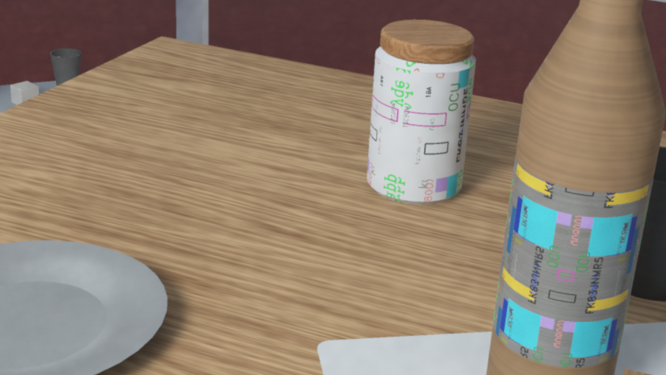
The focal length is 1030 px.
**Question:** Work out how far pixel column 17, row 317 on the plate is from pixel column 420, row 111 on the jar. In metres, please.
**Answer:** 0.335 m.

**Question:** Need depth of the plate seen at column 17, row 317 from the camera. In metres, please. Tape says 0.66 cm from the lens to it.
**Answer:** I think there's been a mix-up: it looks like 0.664 m, not 0.66 cm.

